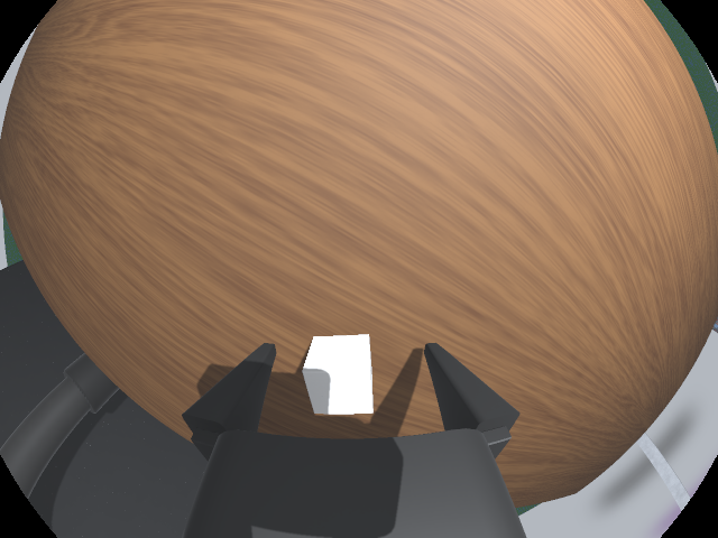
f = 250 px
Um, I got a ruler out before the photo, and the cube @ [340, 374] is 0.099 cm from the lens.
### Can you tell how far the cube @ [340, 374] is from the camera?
0.099 cm can't be right. It looks like about 10.7 cm.

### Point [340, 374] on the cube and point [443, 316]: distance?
6.4 cm

